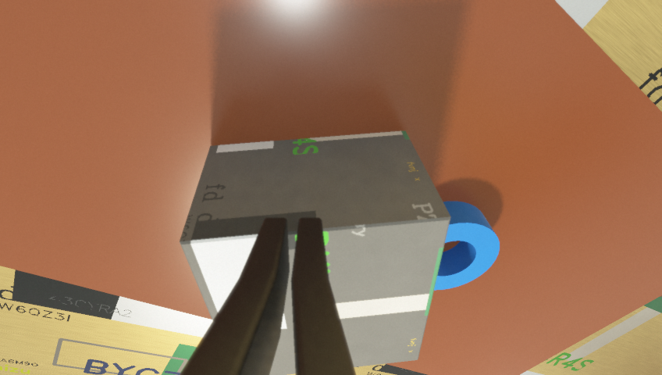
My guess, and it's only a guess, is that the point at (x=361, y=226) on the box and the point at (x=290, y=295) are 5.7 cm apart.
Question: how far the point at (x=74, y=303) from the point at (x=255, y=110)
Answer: About 19.2 cm

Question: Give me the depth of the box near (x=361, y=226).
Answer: About 13 cm

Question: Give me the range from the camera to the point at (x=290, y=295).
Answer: About 15 cm

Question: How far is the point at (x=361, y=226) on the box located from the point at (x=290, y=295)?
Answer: About 4.6 cm

